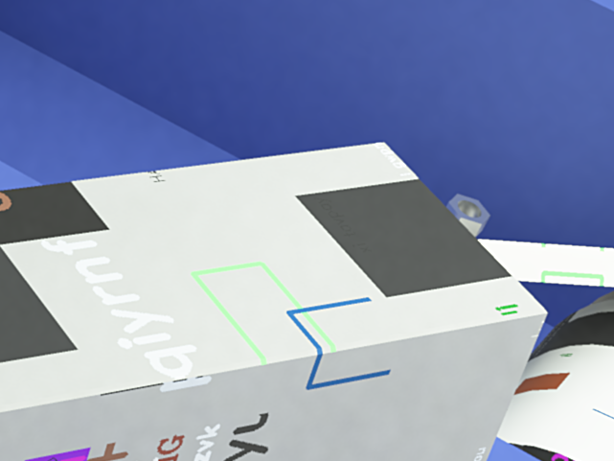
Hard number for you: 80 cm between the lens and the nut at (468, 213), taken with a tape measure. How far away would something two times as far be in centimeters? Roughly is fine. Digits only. 160
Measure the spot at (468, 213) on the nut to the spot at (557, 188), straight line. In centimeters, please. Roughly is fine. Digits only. 4
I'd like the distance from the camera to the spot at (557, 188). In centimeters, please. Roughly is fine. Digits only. 83
